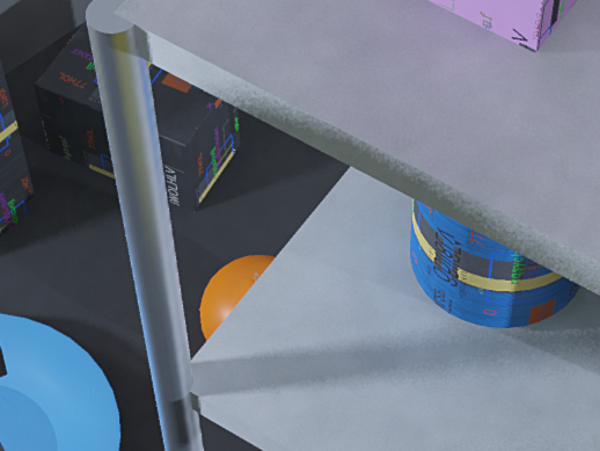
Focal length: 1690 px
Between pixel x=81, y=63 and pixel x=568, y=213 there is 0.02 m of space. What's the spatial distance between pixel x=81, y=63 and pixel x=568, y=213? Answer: That 0.02 m doesn't fit this picture. I'd estimate 0.69 m.
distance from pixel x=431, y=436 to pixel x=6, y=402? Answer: 0.41 m
